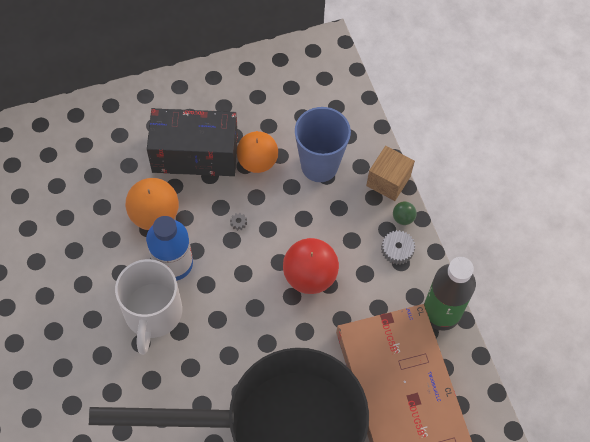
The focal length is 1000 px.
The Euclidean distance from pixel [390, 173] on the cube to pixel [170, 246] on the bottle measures 33.1 centimetres.
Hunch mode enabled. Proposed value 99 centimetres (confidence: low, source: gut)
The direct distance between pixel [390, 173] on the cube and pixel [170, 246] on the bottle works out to 33.1 centimetres.
